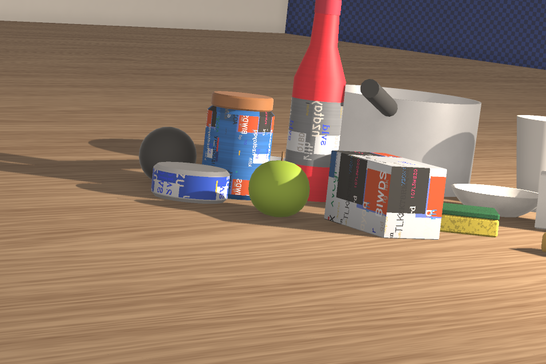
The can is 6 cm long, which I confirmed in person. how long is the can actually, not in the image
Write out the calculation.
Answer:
Real span = 6.0 cm (from the question)
No estimate is needed, so the answer is 6.0 cm.
